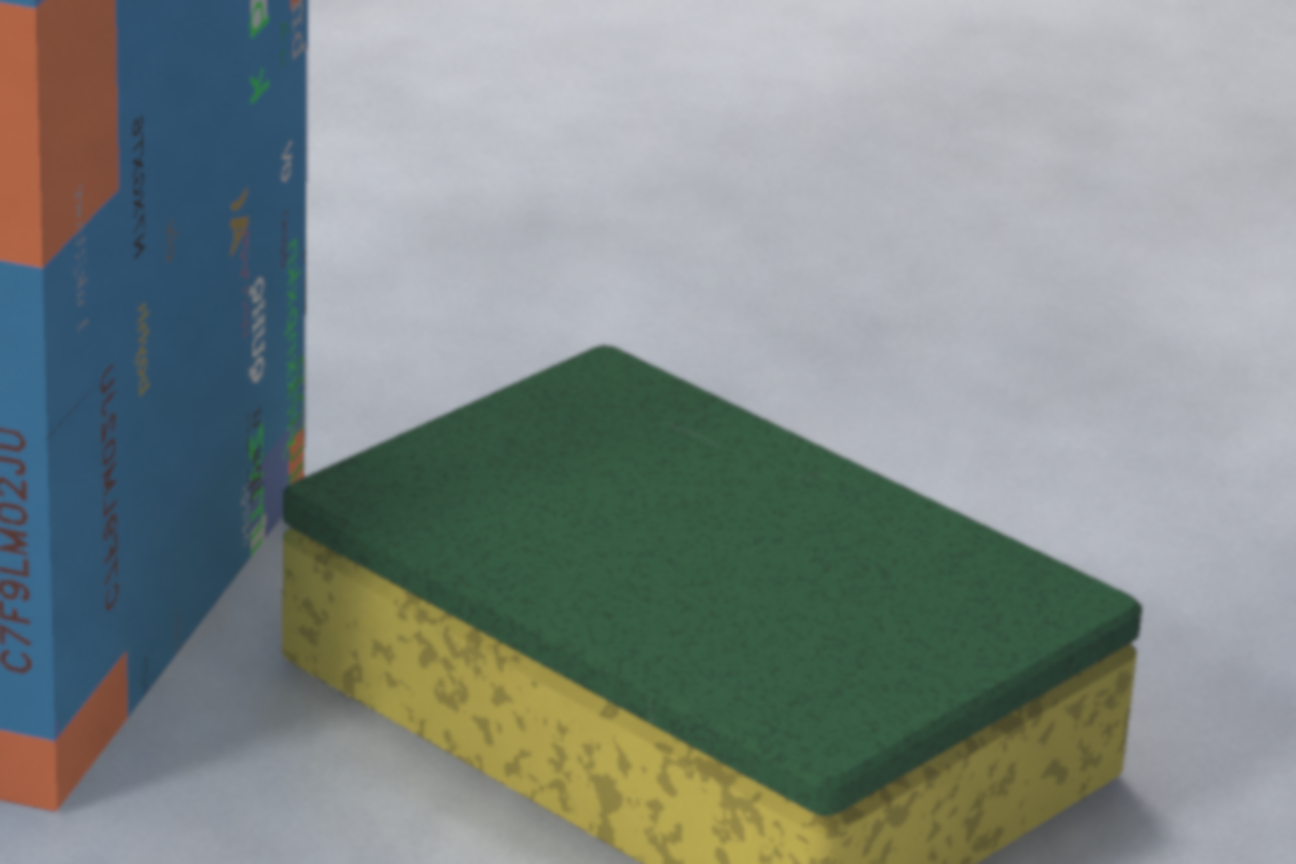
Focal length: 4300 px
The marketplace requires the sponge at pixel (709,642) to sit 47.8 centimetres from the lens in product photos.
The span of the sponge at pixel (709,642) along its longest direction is 11.2 centimetres.
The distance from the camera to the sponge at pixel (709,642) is 56.7 centimetres.
